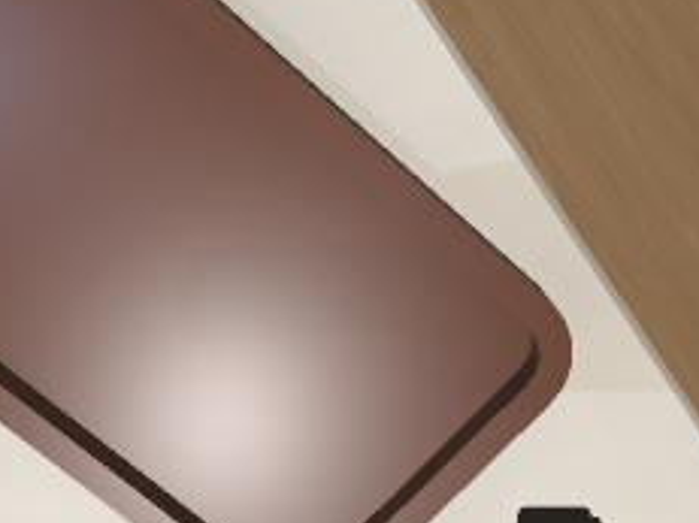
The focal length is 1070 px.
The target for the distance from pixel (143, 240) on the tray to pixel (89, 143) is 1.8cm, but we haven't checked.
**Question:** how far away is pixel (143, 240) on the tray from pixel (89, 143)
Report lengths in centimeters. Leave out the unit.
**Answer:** 2.5

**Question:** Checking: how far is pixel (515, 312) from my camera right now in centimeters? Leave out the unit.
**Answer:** 24.1

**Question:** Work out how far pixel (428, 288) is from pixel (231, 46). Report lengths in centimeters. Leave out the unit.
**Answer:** 7.2

